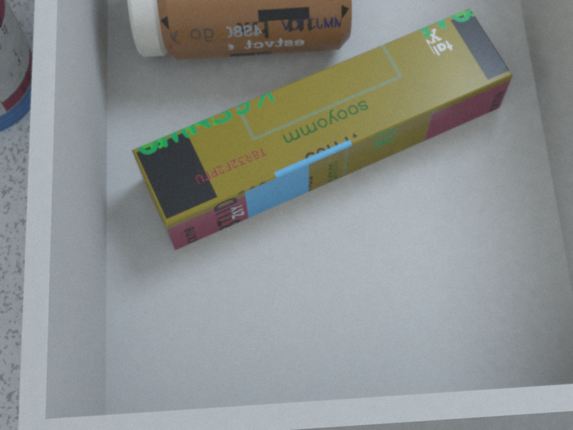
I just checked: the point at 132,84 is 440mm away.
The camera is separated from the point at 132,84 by 440mm.
